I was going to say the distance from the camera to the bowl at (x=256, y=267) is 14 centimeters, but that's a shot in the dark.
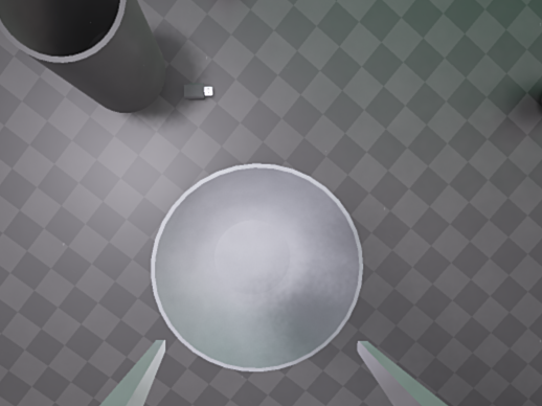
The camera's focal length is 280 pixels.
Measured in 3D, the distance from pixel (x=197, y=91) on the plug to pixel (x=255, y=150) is 8 centimeters.
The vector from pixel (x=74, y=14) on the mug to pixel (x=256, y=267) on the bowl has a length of 26 centimeters.
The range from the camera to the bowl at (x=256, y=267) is 28 centimeters.
